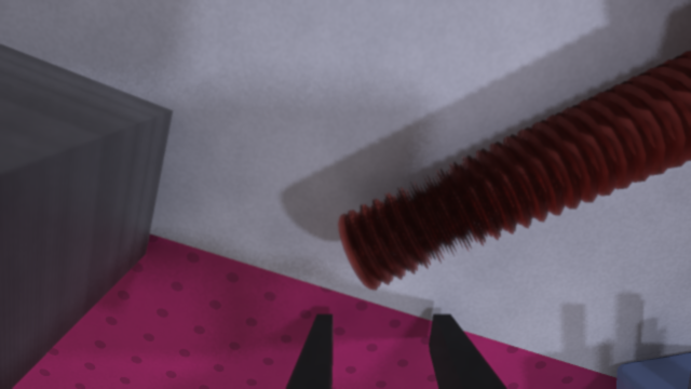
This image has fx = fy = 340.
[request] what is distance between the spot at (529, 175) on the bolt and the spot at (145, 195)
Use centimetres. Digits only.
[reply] 7.1
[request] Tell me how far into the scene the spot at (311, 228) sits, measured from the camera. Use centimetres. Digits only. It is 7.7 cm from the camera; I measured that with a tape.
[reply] 7.7
